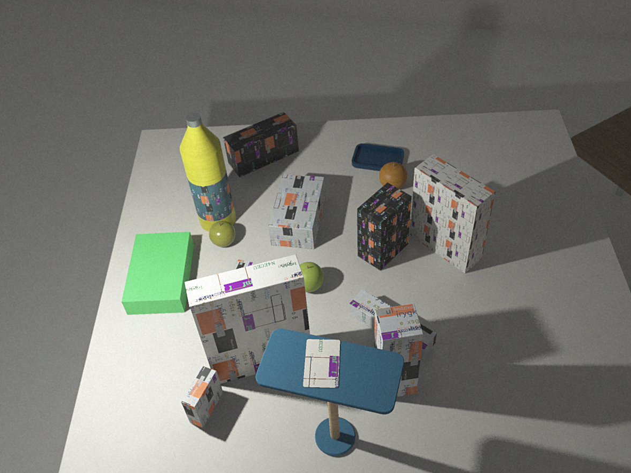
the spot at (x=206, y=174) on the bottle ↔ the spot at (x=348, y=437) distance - 622 millimetres
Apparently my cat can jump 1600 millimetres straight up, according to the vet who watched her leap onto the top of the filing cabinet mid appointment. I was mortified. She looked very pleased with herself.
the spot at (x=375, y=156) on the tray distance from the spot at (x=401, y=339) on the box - 707 millimetres
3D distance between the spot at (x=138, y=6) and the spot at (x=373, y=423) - 3254 millimetres
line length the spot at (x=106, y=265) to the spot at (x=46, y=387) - 525 millimetres
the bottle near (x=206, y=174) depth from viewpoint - 1462 millimetres
